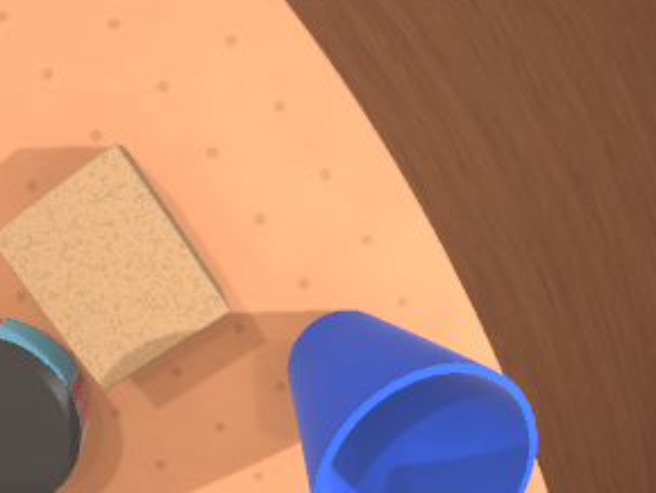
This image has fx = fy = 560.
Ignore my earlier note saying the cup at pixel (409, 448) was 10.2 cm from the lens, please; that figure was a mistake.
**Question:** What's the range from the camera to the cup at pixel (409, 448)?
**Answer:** 23 cm.

